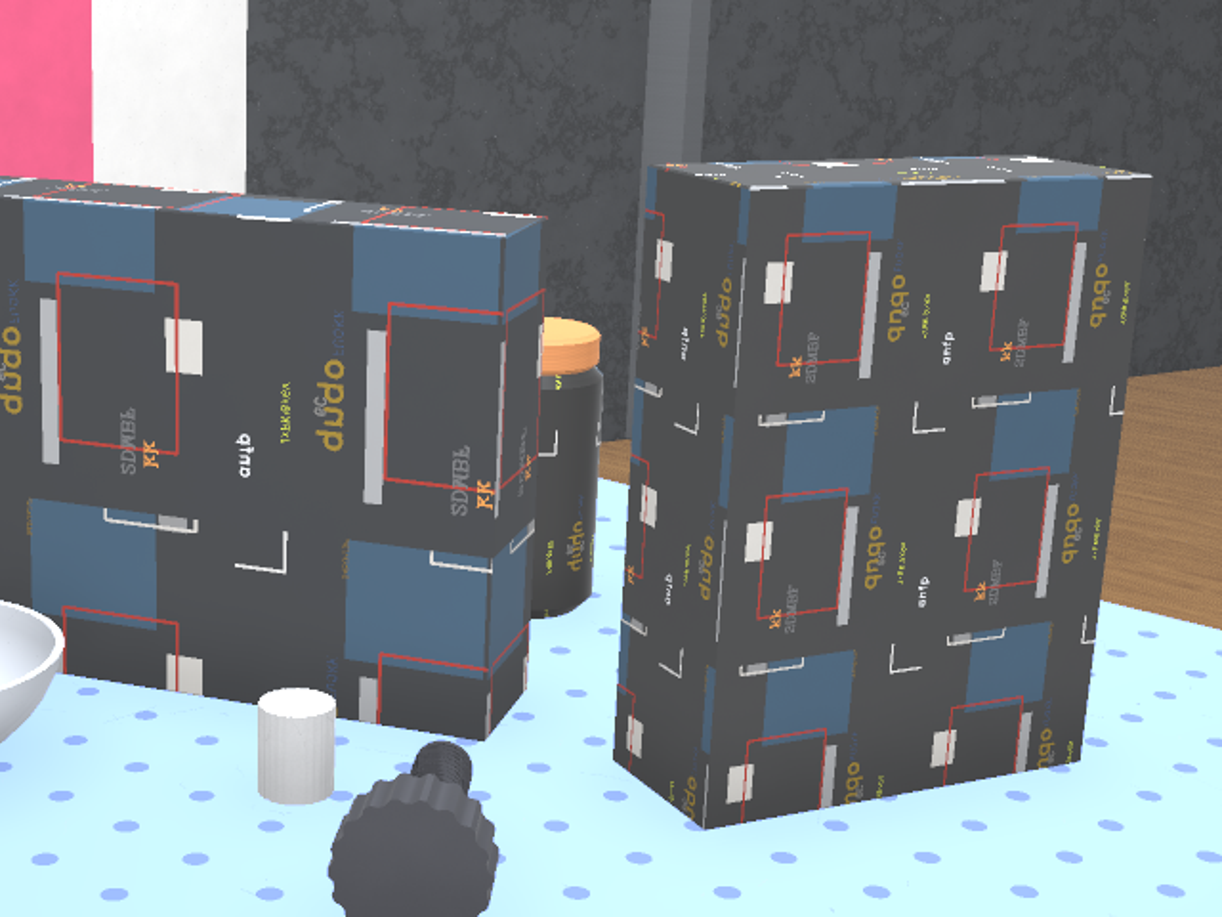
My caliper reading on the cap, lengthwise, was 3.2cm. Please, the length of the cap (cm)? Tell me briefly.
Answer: 3.2 centimeters.
